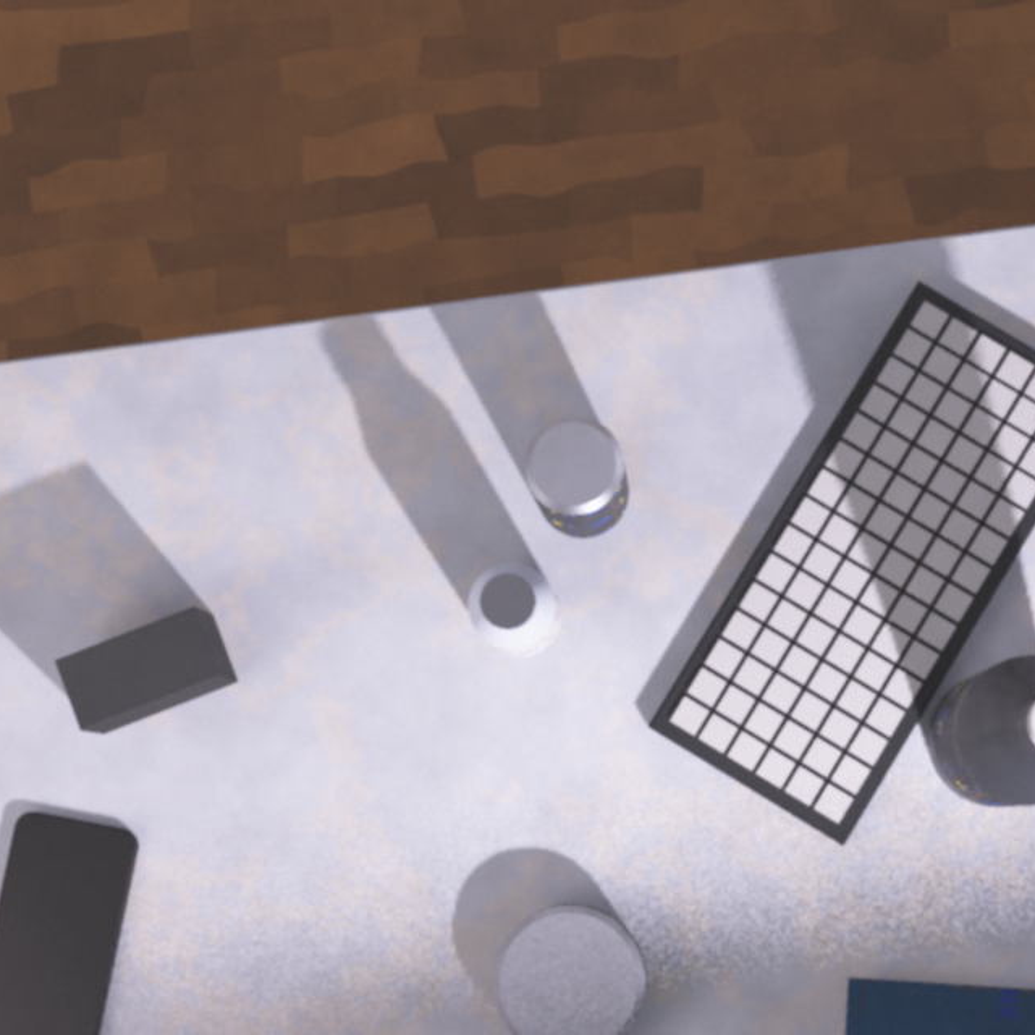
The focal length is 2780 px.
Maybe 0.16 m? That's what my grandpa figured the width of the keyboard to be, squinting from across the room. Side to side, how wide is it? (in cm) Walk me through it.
Distance ~ 158.5 cm
Edge pixels: (783, 503), (977, 620)
Span in pixels = sqrt((977 - 783)**2 + (620 - 503)**2) = 227 px
Physical span = distance * span in pixels / focal length = 158.5 * 227 / 2780 = 12.9 cm
